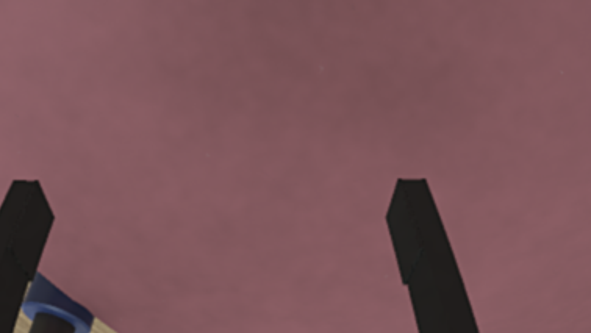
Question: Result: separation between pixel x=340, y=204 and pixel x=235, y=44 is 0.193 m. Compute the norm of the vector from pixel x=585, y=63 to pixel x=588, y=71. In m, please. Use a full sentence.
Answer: Measured point to point, pixel x=585, y=63 and pixel x=588, y=71 are 0.01 m apart.

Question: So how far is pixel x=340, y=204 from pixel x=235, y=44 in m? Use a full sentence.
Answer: Measured point to point, pixel x=340, y=204 and pixel x=235, y=44 are 0.193 m apart.

